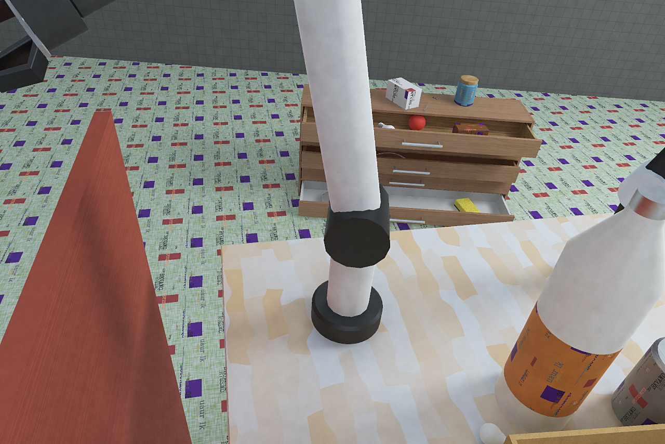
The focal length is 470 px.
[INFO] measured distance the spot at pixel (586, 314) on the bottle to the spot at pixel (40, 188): 2126 mm
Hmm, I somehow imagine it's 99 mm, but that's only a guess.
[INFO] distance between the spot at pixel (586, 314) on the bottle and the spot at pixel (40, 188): 2126 mm
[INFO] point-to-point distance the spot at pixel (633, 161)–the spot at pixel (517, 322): 2330 mm
